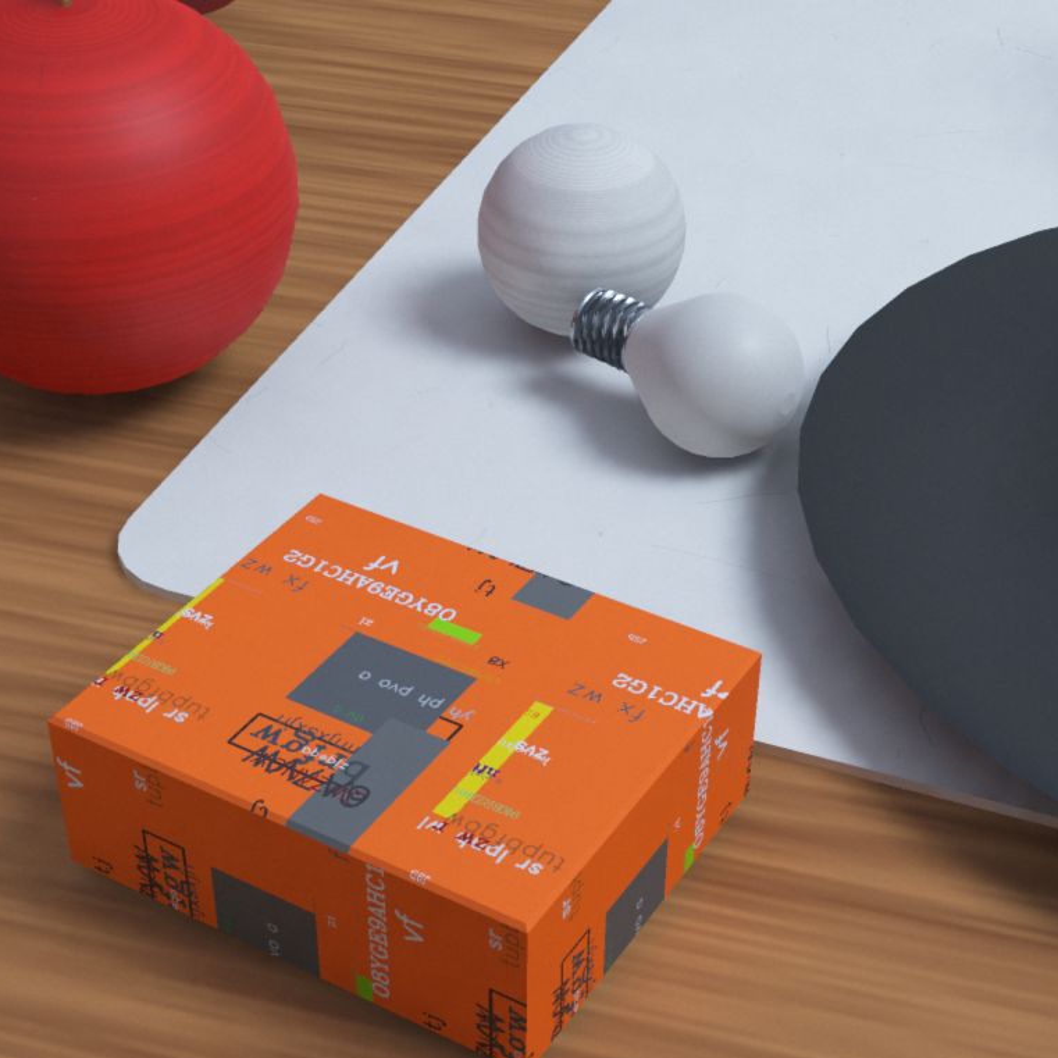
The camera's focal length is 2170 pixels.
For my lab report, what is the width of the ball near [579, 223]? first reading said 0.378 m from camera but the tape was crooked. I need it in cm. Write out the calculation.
Depth ≈ 43.5 cm
Endpoints: (482, 258), (677, 190)
Size in the image = sqrt((677 - 482)^2 + (258 - 190)^2) = 207 px
Actual size = depth * size in the image / focal length = 43.5 * 207 / 2170 = 4.1 cm
